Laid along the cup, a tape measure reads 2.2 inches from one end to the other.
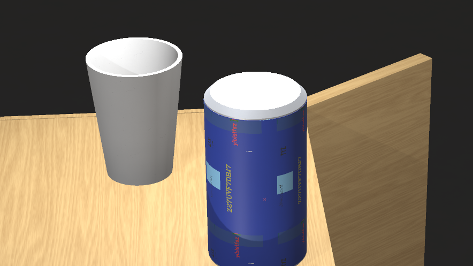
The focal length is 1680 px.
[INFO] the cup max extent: 2.2 inches
